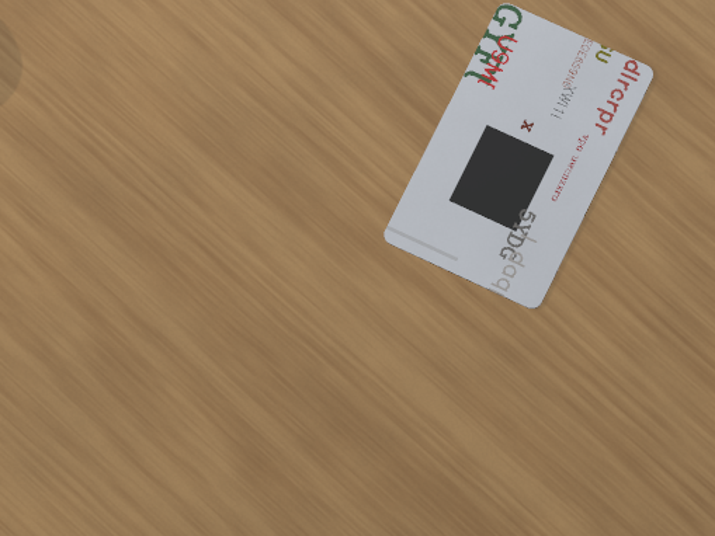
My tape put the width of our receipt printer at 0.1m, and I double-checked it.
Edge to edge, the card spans 0.05m.
